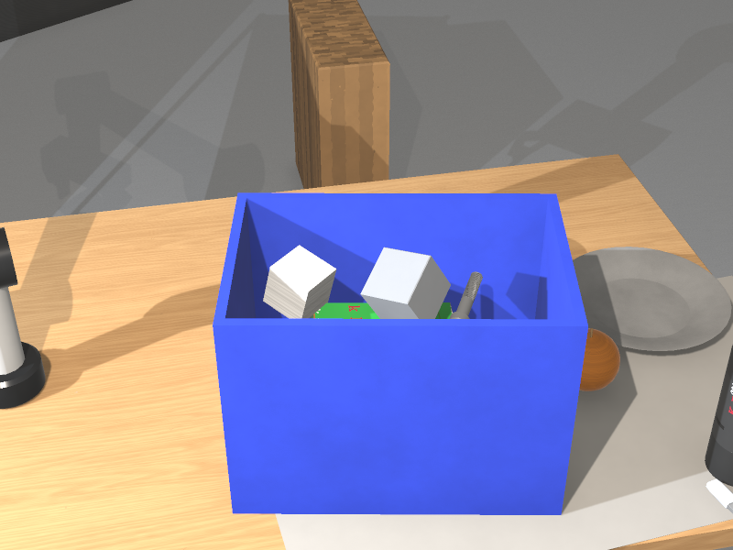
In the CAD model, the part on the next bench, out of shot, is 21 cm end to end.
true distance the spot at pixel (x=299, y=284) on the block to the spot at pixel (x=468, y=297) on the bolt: 16.2 cm
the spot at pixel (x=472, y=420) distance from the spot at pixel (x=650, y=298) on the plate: 41.3 cm
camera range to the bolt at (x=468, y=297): 103.7 cm
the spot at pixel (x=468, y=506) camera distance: 102.2 cm
